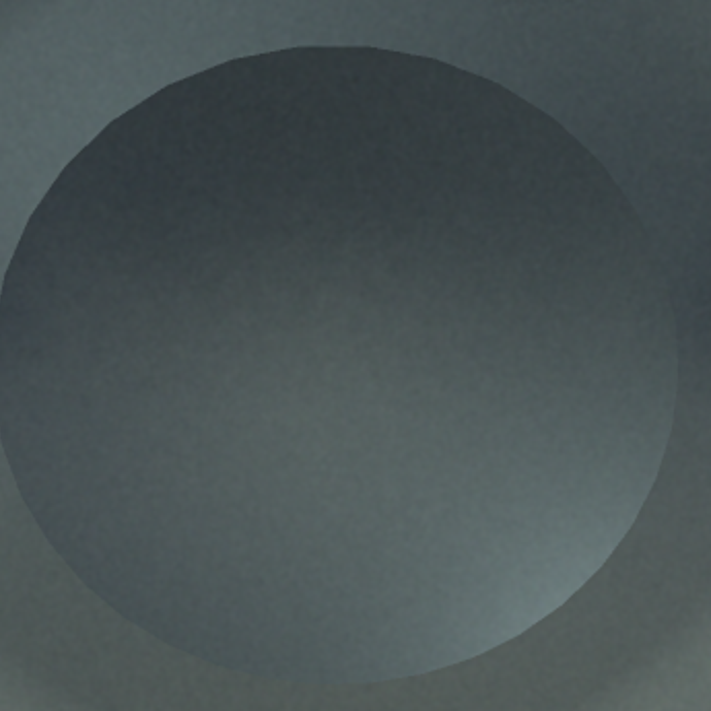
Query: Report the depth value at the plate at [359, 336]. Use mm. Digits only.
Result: 152
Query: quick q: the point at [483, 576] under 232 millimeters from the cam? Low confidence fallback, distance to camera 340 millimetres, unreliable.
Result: Yes
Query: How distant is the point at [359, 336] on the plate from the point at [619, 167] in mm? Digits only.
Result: 49
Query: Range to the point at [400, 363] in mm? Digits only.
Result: 153
